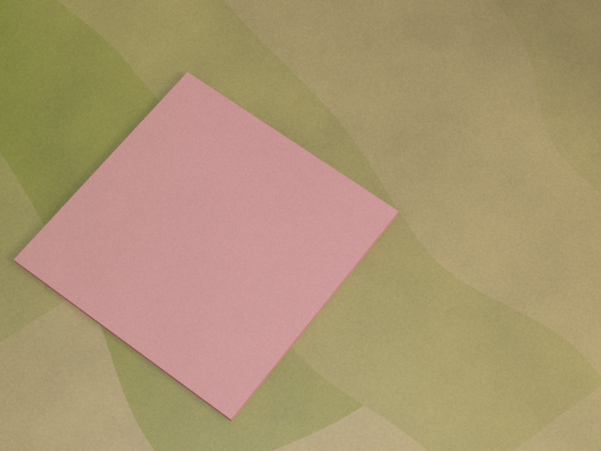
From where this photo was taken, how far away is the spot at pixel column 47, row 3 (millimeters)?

444 mm

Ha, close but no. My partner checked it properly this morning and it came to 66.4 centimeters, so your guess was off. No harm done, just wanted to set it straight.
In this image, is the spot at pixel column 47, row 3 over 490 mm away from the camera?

yes

